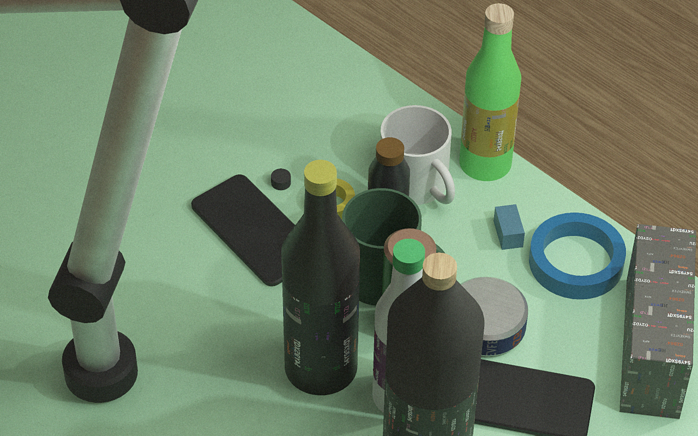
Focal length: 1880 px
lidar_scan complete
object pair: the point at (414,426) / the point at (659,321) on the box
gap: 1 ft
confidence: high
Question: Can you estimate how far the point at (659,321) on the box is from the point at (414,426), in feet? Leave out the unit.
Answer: 1

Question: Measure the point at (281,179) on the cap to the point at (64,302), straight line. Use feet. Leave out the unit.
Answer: 1.3

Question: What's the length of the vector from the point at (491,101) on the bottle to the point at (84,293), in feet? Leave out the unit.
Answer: 1.8

